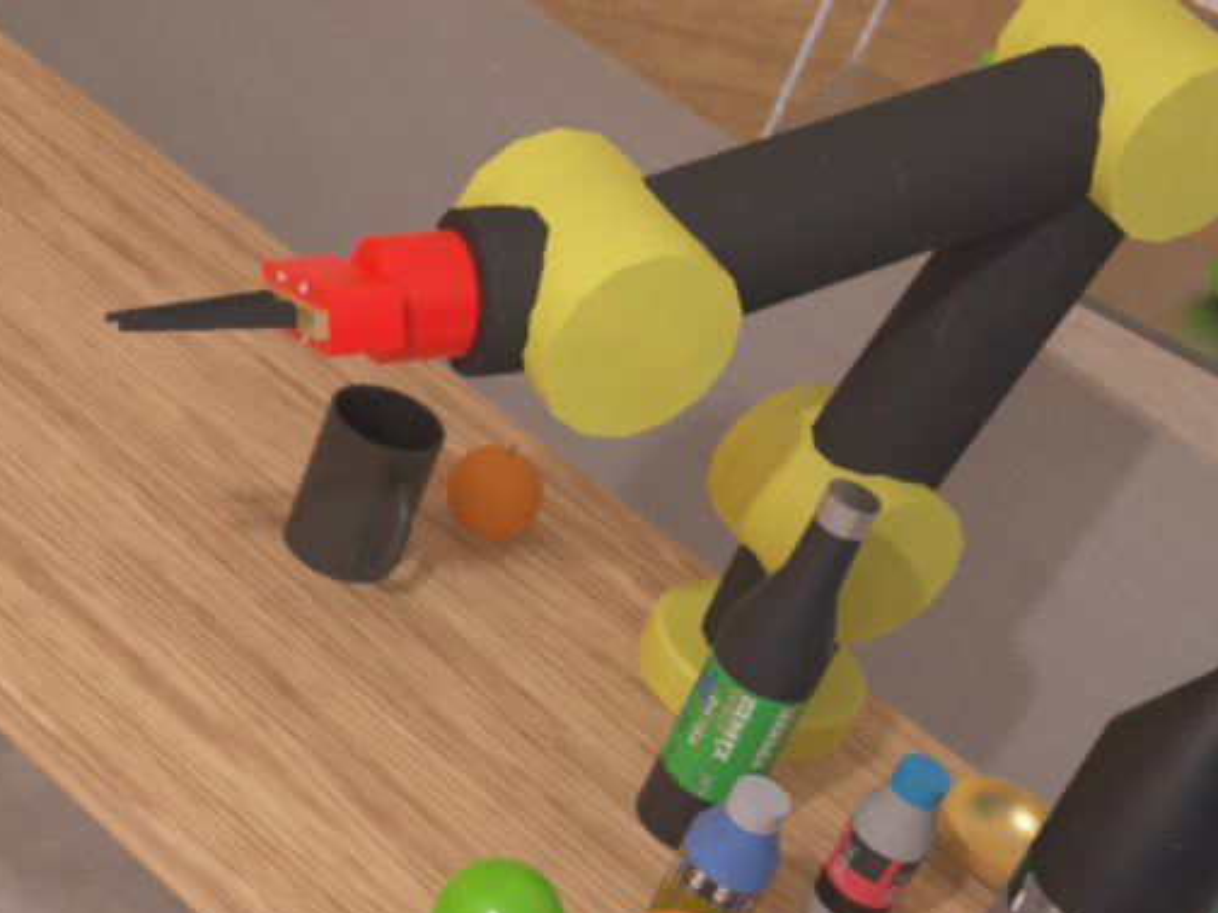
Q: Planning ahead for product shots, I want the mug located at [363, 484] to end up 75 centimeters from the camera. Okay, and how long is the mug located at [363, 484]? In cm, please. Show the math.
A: Distance ≈ 139.8 cm
Edge pixels: (330, 575), (398, 391)
Size in the image = √((398 − 330)² + (575 − 391)²) = 196 px
Focal length ≈ 2350 px
Real size = distance × size in the image / focal length = 139.8 × 196 / 2350 = 11.7 cm
